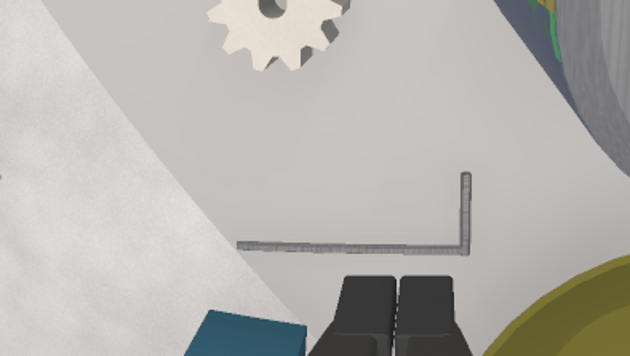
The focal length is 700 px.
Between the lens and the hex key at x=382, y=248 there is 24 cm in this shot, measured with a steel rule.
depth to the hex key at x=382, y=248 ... 24 cm
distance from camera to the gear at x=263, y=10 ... 20 cm
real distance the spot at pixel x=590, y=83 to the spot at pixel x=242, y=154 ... 17 cm
